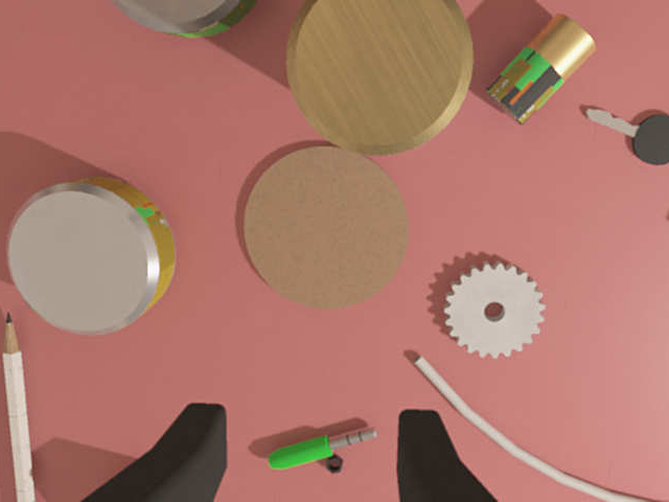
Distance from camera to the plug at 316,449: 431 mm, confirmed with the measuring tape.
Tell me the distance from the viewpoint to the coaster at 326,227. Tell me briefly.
404 mm from the camera.
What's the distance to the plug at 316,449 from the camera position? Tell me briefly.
431 mm from the camera.
